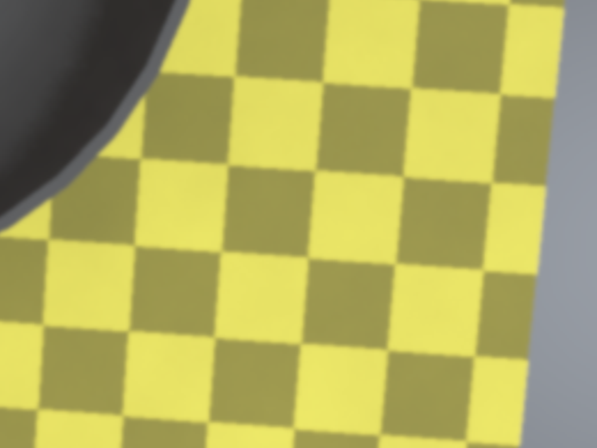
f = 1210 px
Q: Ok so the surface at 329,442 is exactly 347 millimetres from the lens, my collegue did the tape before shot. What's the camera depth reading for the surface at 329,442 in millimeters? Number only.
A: 347
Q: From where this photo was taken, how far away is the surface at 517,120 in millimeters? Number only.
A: 348
